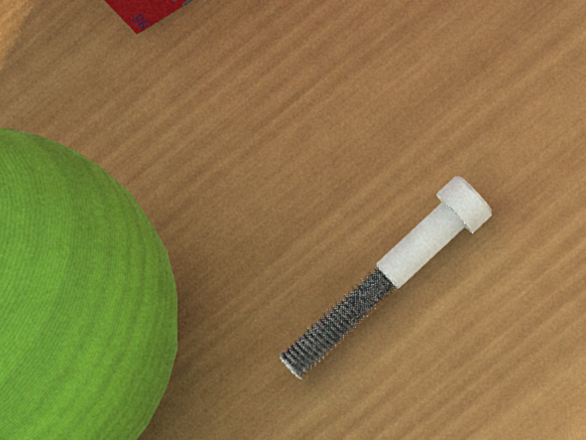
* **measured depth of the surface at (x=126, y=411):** 229 millimetres
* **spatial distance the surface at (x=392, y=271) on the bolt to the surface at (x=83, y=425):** 57 millimetres
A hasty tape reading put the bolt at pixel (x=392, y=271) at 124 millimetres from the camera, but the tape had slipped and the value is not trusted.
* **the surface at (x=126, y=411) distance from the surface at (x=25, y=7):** 137 millimetres
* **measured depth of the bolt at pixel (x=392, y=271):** 239 millimetres
